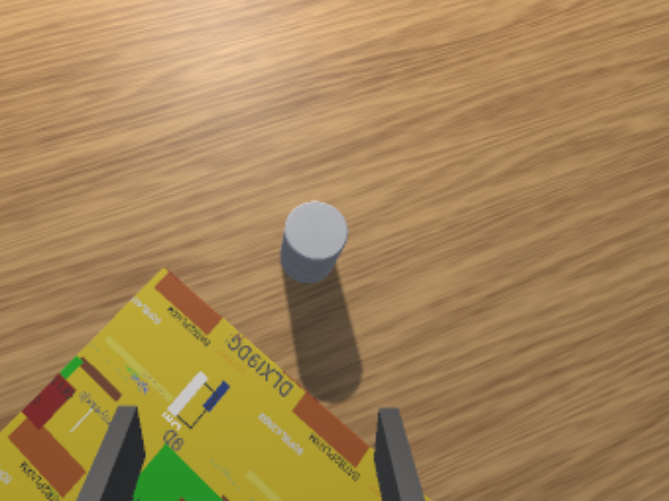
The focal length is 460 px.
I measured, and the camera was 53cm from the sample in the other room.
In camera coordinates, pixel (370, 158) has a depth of 31cm.
